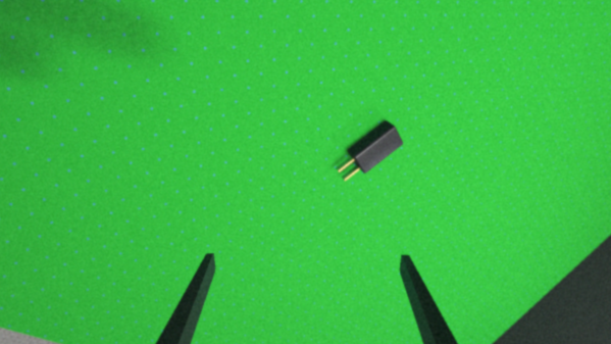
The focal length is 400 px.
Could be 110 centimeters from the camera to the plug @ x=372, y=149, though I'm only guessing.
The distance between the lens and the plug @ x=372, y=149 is 36.3 centimeters.
